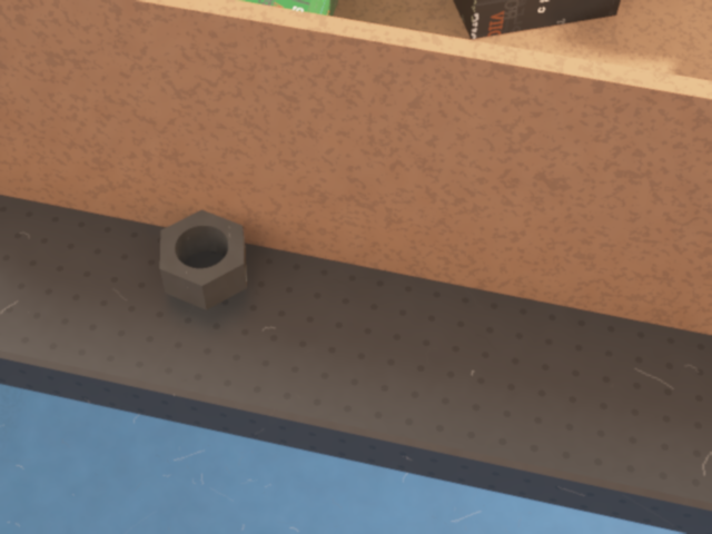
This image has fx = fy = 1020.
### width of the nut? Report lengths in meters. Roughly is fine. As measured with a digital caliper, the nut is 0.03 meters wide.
0.03 meters.

